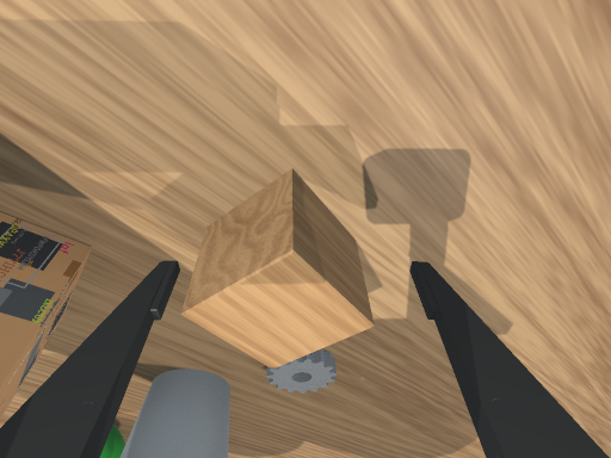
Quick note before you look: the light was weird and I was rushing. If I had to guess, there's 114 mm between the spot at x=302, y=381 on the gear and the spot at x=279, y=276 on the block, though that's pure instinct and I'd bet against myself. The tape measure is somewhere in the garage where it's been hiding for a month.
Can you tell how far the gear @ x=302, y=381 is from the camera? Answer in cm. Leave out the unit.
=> 21.4
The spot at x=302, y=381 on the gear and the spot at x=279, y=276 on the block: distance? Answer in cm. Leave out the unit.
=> 14.2
